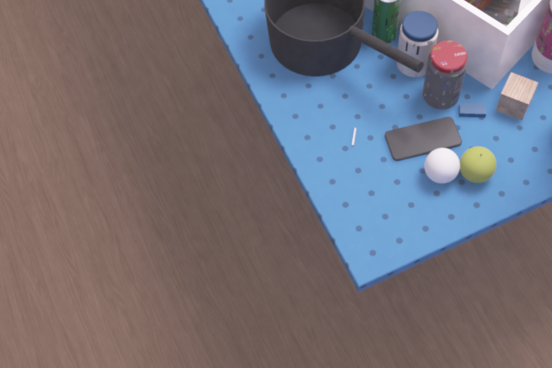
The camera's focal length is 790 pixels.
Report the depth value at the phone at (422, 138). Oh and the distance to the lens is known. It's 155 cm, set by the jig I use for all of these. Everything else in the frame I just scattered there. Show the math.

Depth = 155.0 cm (given)
No estimate is needed, so the answer is 155.0 cm.
